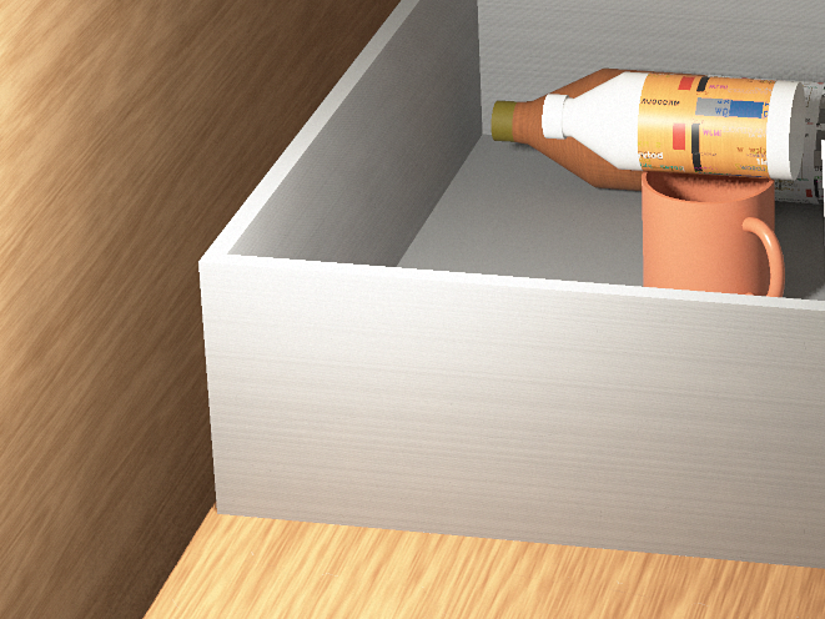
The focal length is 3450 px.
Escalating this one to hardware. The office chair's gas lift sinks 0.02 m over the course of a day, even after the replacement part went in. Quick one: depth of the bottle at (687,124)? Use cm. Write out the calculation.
Real size ≈ 17.7 cm
Opposite edges: (543, 116), (804, 131)
Size in pixels = √((804 - 543)² + (131 - 116)²) = 261 px
Distance from the camera = focal length · real size / size in pixels = 3450 · 17.7 / 261 = 234.0 cm
